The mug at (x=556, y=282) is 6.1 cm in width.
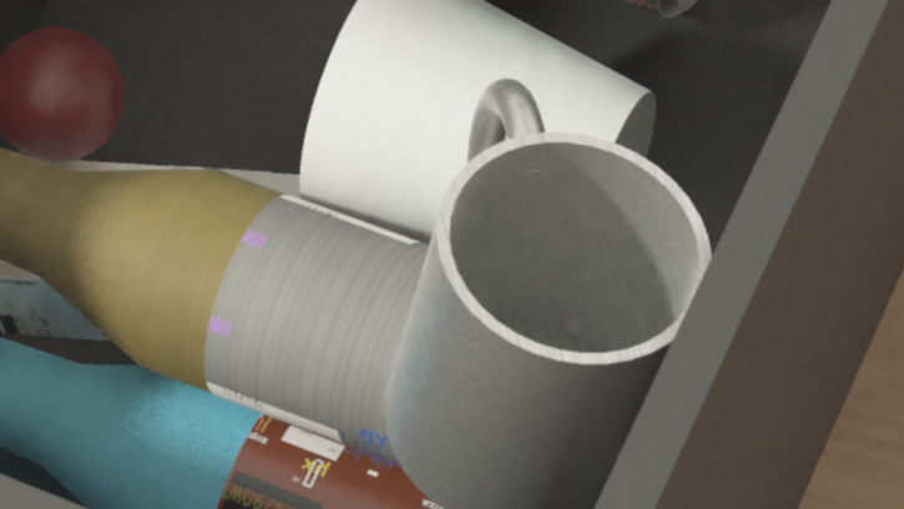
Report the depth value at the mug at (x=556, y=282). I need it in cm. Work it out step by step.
Actual size ~ 6.1 cm (your figure)
Endpoints: (422, 268), (655, 377)
Size in pixels = sqrt((655 - 422)**2 + (377 - 268)**2) = 257 px
Focal length ~ 3370 px
Depth = focal length * actual size / size in pixels = 3370 * 6.1 / 257 = 80.0 cm
